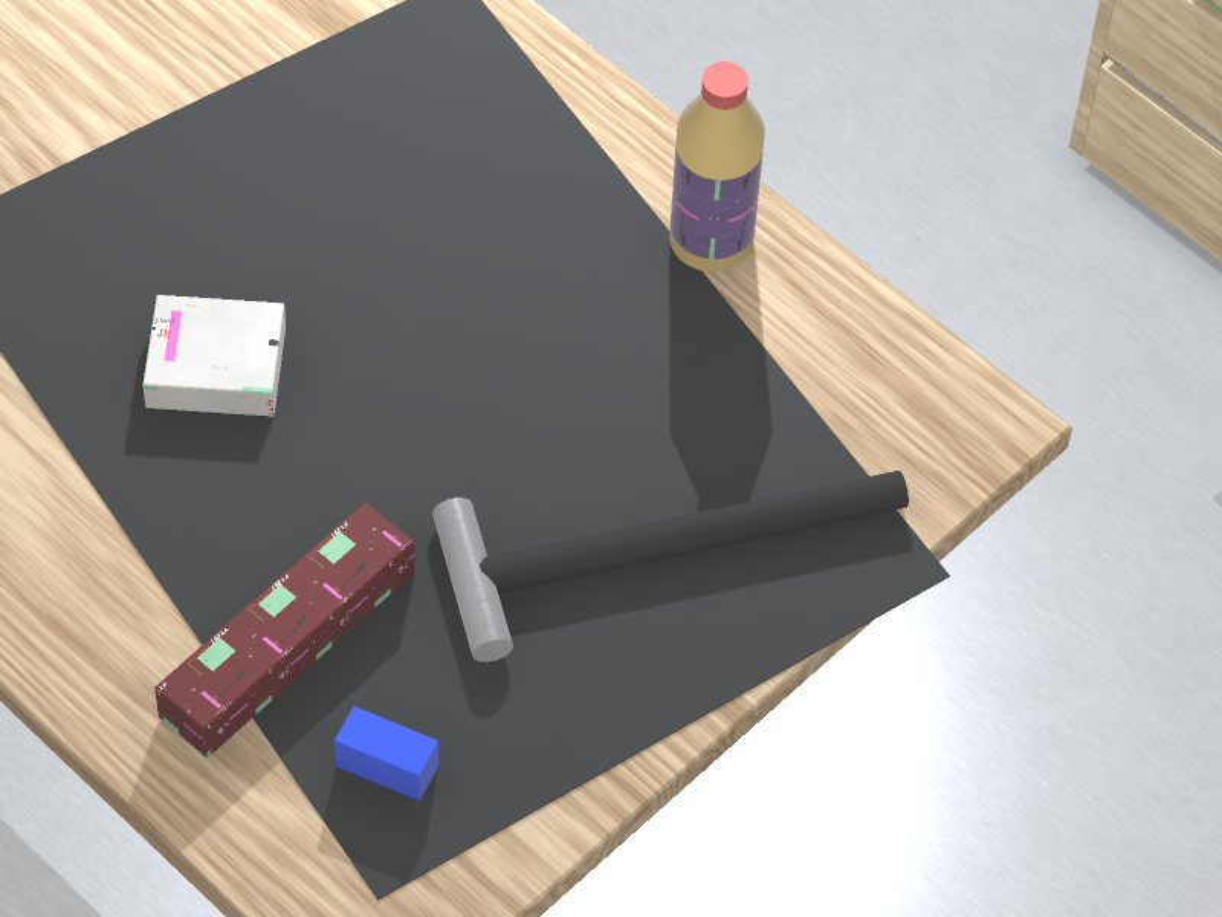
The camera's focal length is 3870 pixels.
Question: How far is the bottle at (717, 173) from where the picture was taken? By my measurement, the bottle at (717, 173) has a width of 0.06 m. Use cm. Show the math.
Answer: Actual size ≈ 6.0 cm (as stated)
Endpoints: (675, 163), (759, 169)
Apparent size = sqrt((759 - 675)^2 + (169 - 163)^2) = 84 px
Distance from the camera = focal length * actual size / apparent size = 3870 * 6.0 / 84 = 276.4 cm
